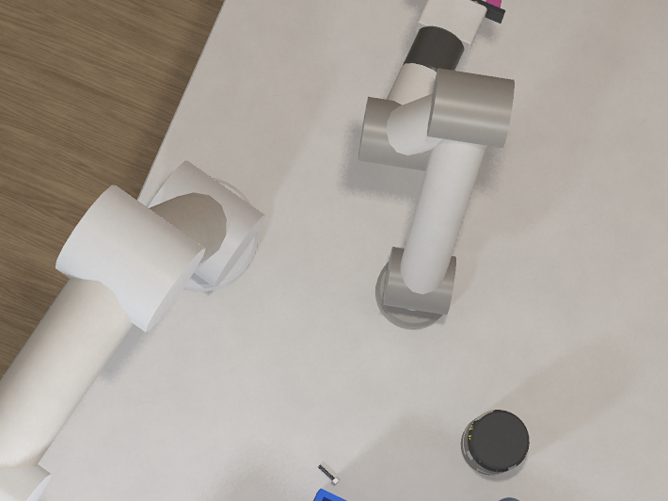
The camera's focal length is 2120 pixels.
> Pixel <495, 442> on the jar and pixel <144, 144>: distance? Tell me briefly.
roughly 1.13 m
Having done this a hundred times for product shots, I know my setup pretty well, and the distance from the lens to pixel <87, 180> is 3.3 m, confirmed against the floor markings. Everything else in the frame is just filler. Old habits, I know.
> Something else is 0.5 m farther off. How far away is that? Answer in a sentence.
That comes to 3.8 m.
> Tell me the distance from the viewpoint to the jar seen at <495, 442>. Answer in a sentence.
It's 2.37 m away.
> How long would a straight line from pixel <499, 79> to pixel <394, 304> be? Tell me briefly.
0.44 m
